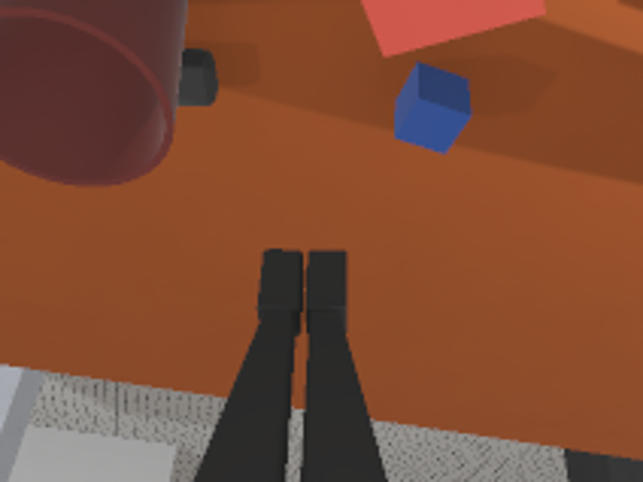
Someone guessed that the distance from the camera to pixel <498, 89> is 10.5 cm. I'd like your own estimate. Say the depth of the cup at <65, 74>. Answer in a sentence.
Its depth is about 29.2 cm.

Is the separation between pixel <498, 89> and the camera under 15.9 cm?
nope

